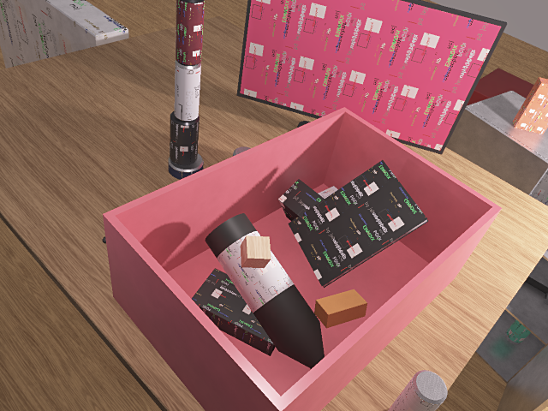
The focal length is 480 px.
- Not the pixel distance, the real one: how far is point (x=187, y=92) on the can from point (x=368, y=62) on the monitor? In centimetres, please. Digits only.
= 45.3
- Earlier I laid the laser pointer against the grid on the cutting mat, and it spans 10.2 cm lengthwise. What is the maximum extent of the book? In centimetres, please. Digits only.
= 23.3
